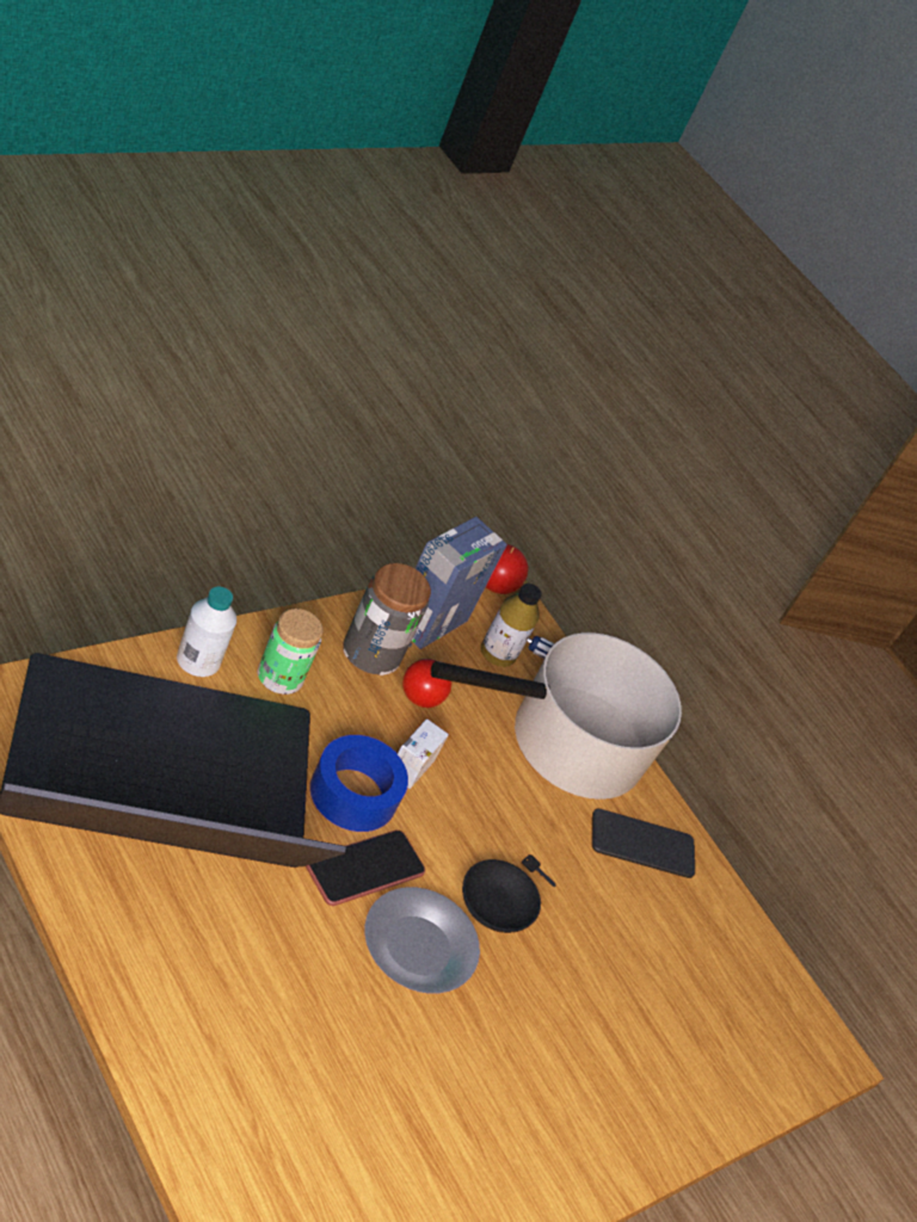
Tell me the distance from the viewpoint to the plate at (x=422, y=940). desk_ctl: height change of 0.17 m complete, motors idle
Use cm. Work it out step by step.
Actual size ≈ 14.2 cm
Edge pixels: (367, 913), (475, 967)
Size in pixels = √((475 - 367)² + (967 - 913)²) = 121 px
Focal length ≈ 1610 px
Depth = focal length · actual size / size in pixels = 1610 · 14.2 / 121 = 188.9 cm
